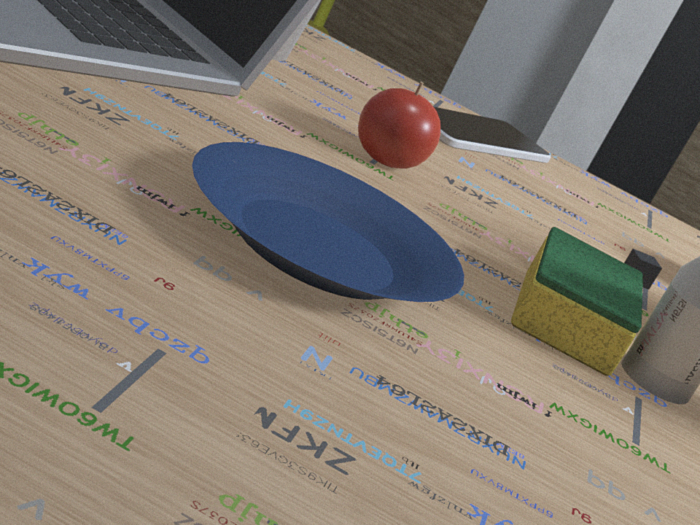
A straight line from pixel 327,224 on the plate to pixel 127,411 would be 27 centimetres long.
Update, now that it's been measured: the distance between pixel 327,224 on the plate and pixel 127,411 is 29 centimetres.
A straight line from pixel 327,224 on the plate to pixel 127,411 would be 29 centimetres long.
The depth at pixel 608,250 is 99 centimetres.
